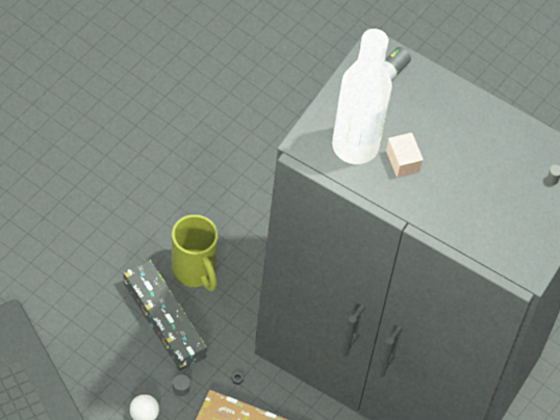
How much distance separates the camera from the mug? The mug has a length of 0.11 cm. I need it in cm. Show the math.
0.11 cm can't be right, so I'll go by the picture.
Physical size ≈ 11.2 cm
Endpoints: (194, 215), (194, 286)
Size in pixels = 286 - 215 = 71 px
Focal length ≈ 1890 px
Distance from the camera = focal length · physical size / size in pixels = 1890 · 11.2 / 71 = 298.1 cm
